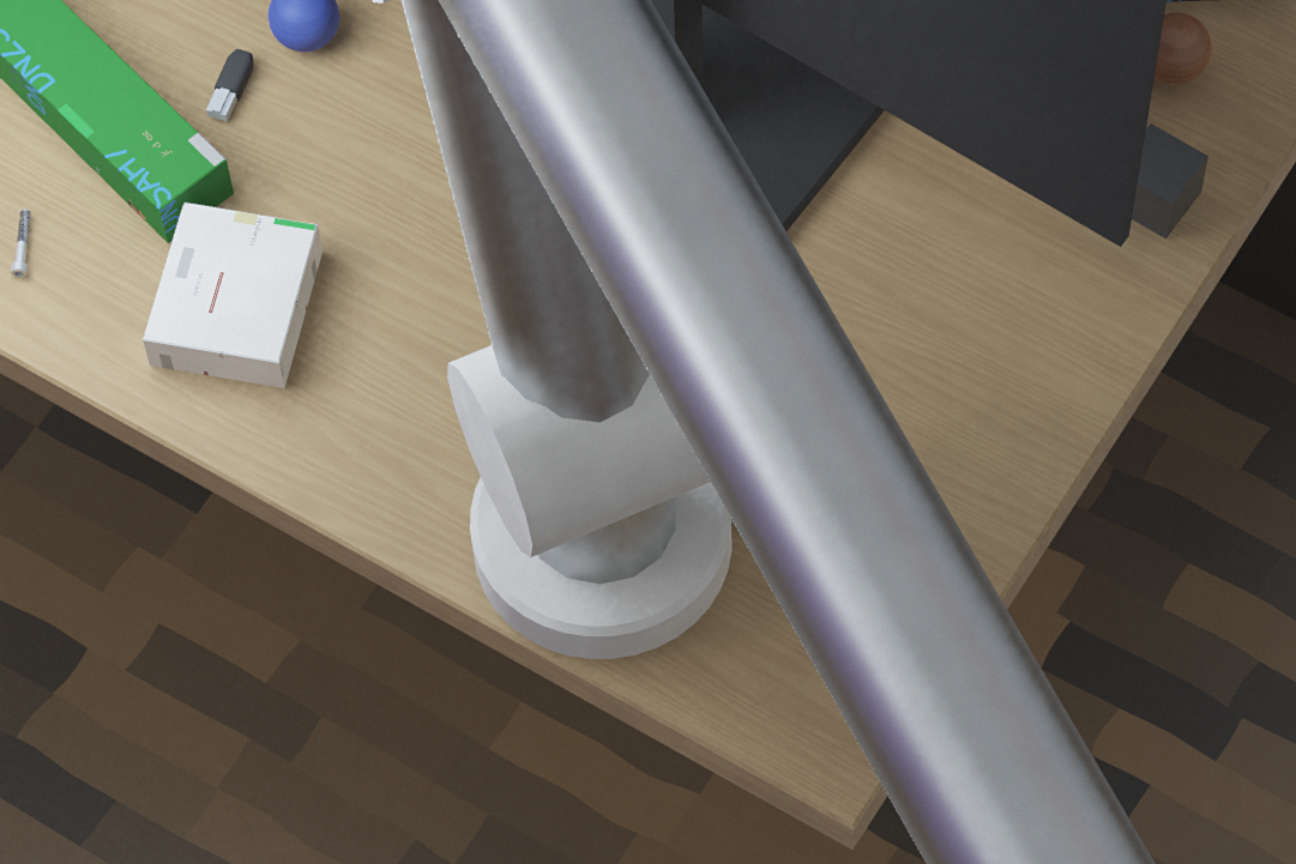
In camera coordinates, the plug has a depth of 2.21m.
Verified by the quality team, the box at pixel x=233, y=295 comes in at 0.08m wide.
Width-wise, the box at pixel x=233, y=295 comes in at 0.08m.
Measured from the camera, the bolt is 2.18m away.
